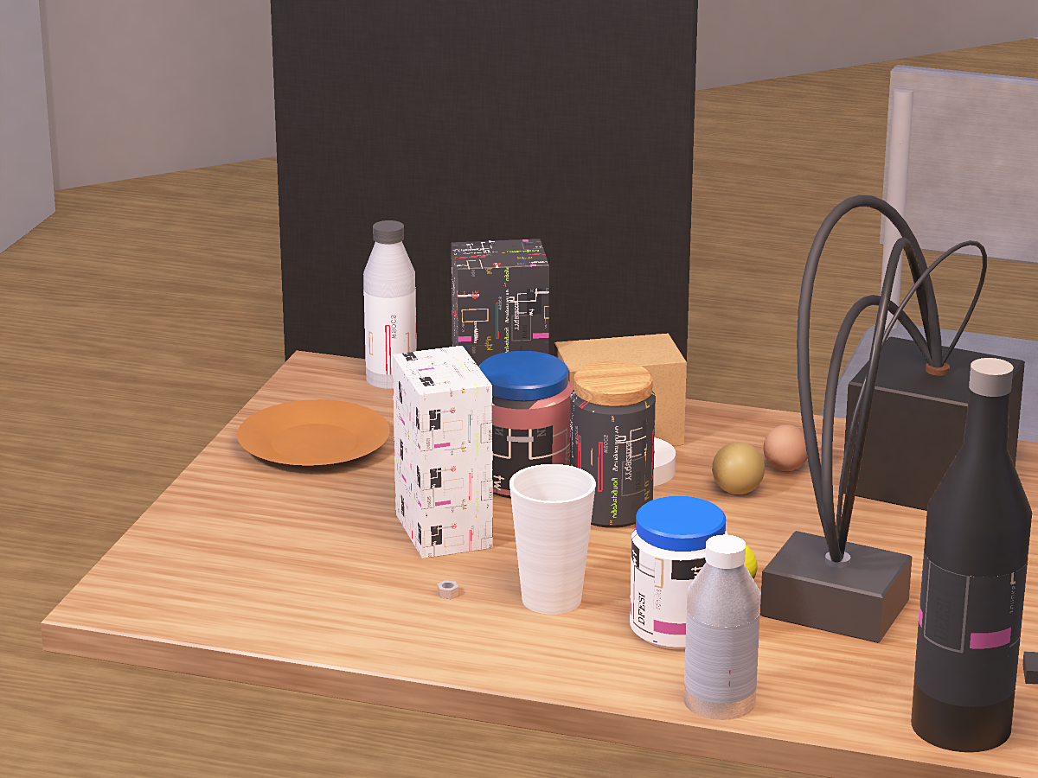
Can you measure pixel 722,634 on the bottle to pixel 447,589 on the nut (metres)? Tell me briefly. ~0.29 metres
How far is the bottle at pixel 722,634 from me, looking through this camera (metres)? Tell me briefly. About 1.92 metres.
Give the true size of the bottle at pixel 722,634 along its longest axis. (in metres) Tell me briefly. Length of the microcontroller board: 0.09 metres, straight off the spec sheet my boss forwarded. Around 0.15 metres long.
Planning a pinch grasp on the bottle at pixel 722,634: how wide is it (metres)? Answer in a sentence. That'd be about 0.05 metres.
